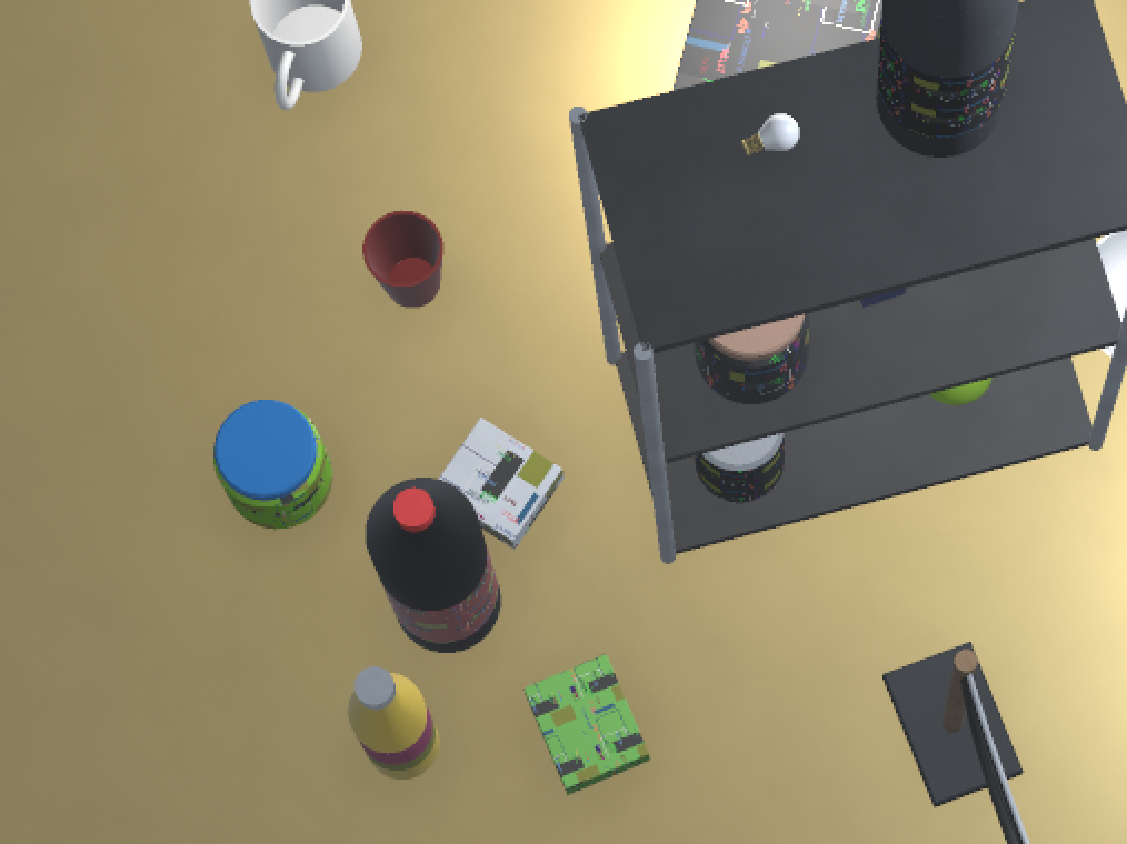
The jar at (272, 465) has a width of 0.3 feet.
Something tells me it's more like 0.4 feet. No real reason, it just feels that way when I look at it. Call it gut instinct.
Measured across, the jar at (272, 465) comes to 0.3 feet.
